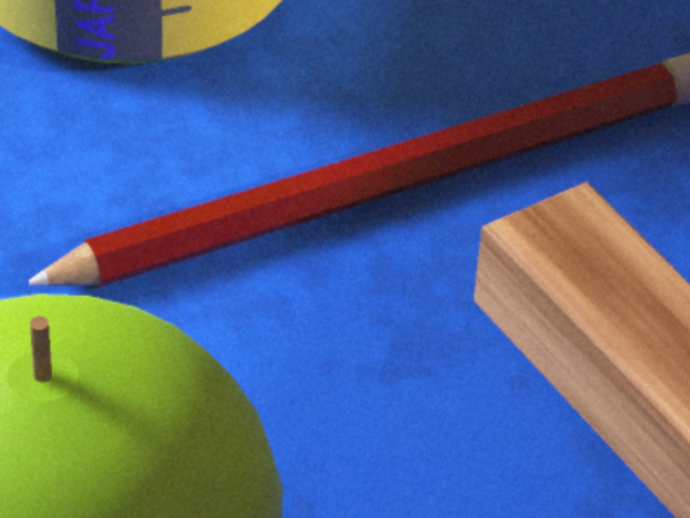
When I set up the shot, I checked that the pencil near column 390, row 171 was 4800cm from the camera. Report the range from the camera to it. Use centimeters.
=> 4800cm can't be right. It looks like about 45.3cm.
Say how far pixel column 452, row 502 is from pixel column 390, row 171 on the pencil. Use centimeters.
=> Approximately 7.2cm
